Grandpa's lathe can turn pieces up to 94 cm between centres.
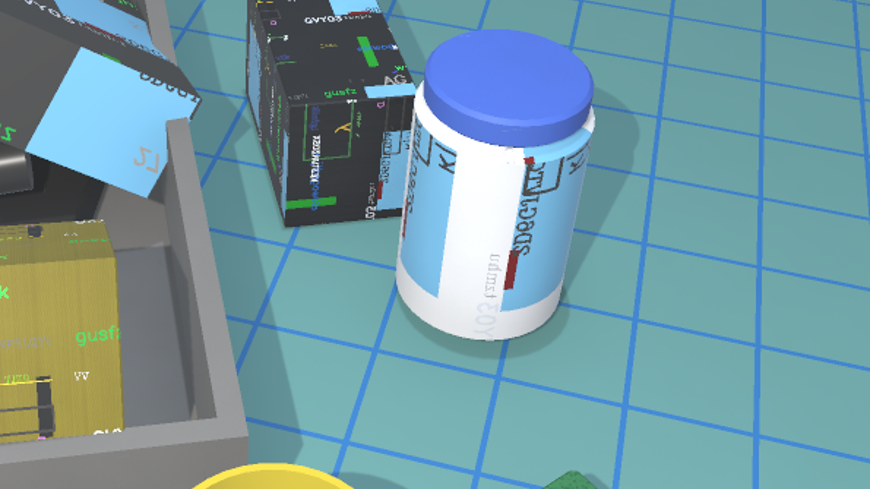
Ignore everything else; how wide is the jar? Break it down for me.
Distance ≈ 64.6 cm
Endpoints: (407, 167), (577, 201)
Size in the image = √((577 − 407)² + (201 − 167)²) = 173 px
Focal length ≈ 1420 px
Real size = distance × size in the image ÷ focal length = 64.6 × 173 ÷ 1420 = 7.9 cm
